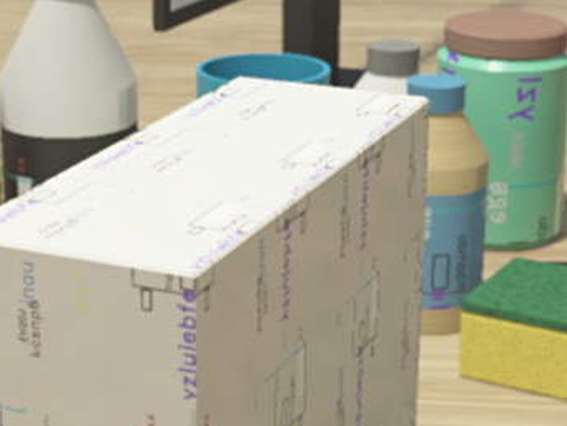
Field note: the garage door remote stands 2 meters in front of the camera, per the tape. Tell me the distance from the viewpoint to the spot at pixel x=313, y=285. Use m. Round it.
0.39
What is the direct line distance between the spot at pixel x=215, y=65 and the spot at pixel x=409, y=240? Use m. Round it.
0.52
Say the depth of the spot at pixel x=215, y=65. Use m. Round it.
0.97
